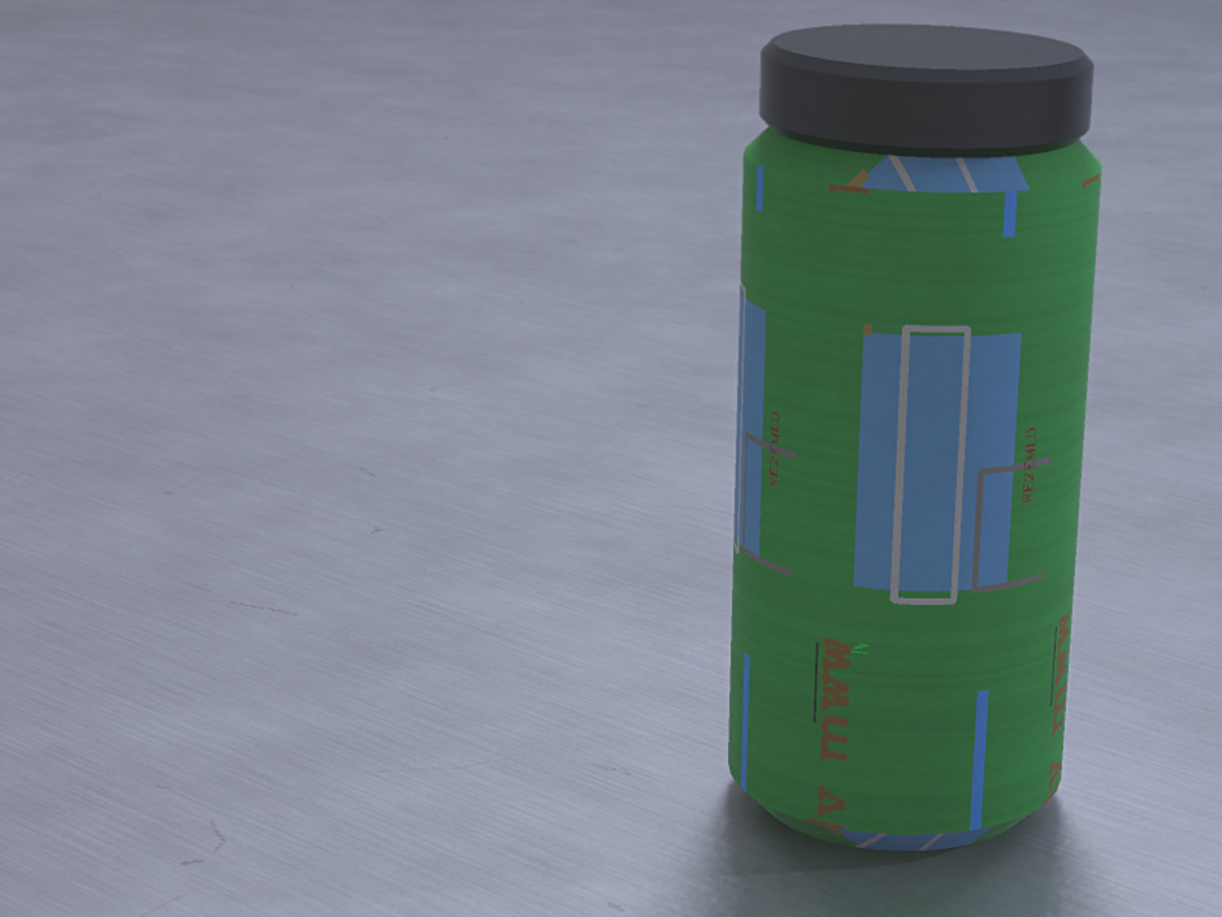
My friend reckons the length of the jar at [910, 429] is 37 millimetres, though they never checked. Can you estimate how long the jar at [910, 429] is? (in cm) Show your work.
Distance ≈ 49.1 cm
Endpoints: (877, 848), (932, 25)
Apparent size = √((932 − 877)² + (848 − 25)²) = 825 px
Focal length ≈ 2700 px
True size = distance × apparent size ÷ focal length = 49.1 × 825 ÷ 2700 = 15.0 cm
